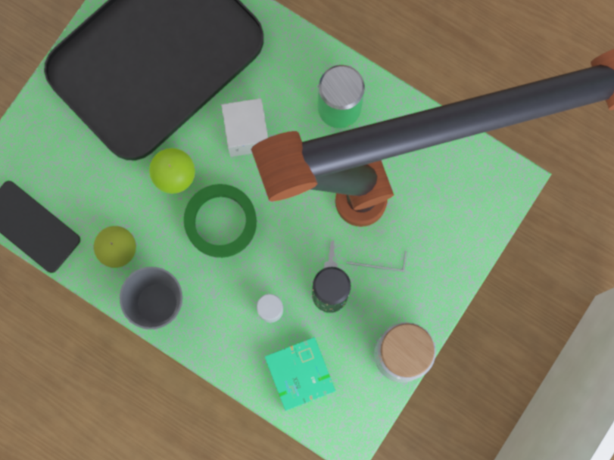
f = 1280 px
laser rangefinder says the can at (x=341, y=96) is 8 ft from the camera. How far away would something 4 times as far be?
32 ft.
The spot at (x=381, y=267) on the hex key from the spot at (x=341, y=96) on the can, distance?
About 1.2 ft.
